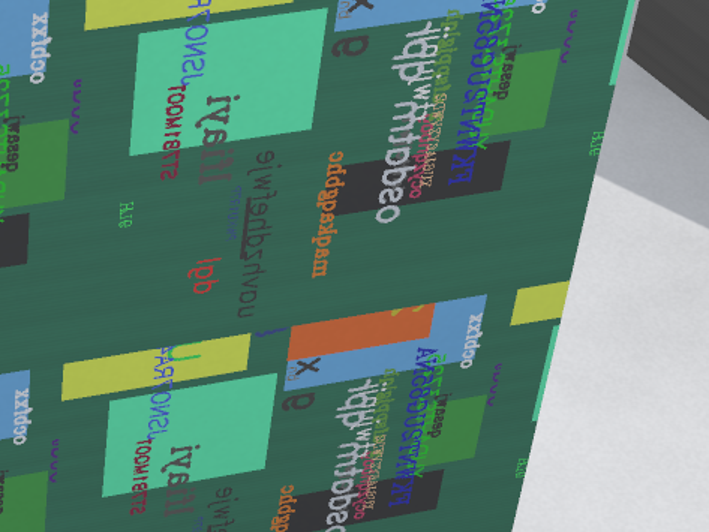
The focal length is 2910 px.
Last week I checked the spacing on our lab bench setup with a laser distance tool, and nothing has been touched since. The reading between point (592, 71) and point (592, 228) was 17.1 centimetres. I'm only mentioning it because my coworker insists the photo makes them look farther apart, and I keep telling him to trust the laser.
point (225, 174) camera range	26 centimetres
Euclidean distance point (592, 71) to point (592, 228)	17.1 centimetres
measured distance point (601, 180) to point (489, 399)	15.3 centimetres
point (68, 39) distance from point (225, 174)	2.4 centimetres
